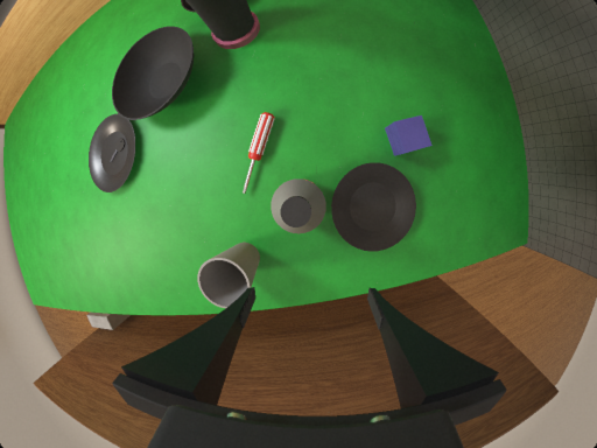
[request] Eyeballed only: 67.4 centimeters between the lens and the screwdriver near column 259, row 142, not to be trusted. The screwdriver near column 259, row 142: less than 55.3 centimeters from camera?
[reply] yes
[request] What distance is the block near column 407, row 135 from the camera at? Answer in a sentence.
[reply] The z-distance from the camera to the block near column 407, row 135 is 29.5 centimeters.
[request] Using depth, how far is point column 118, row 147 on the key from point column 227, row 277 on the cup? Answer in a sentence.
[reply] The straight-line distance between point column 118, row 147 on the key and point column 227, row 277 on the cup is 35.9 centimeters.
